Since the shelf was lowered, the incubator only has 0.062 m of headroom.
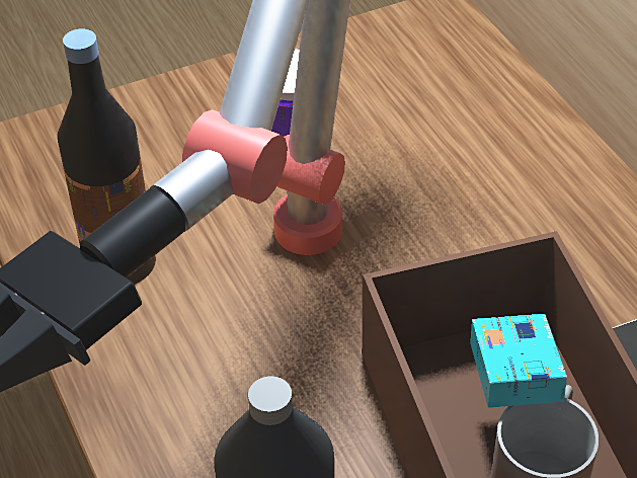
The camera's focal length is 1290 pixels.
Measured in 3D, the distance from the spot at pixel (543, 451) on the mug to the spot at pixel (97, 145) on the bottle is 0.513 m.
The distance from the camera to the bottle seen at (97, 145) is 1.24 m.
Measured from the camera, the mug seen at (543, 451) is 1.218 m away.
